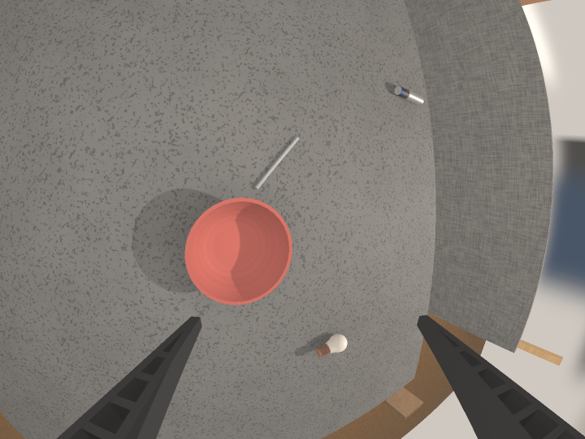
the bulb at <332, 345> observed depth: 10.9 inches
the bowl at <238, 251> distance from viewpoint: 8.8 inches
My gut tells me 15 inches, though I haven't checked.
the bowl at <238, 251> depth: 8.8 inches
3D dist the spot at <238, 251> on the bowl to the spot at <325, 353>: 6.6 inches
